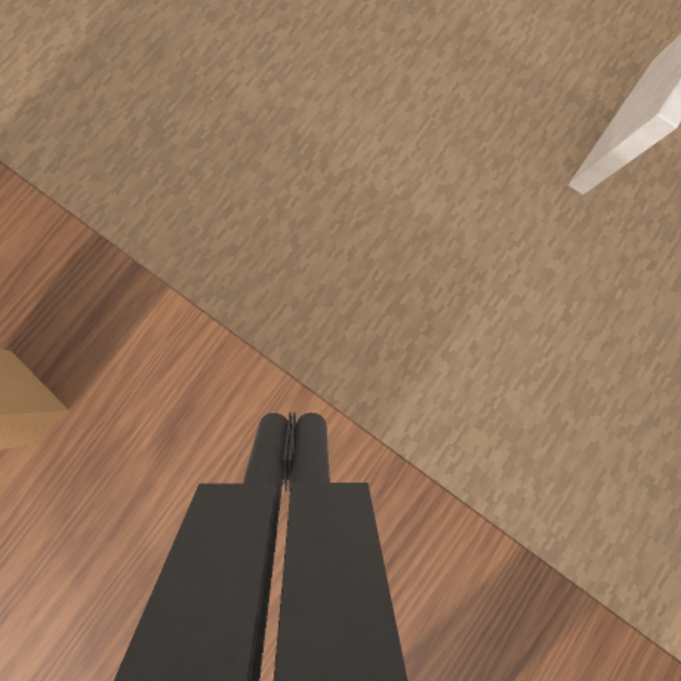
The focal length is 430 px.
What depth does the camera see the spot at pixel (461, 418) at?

About 123.9 cm.

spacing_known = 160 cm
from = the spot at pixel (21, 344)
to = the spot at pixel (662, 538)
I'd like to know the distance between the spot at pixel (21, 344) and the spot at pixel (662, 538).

160 cm.

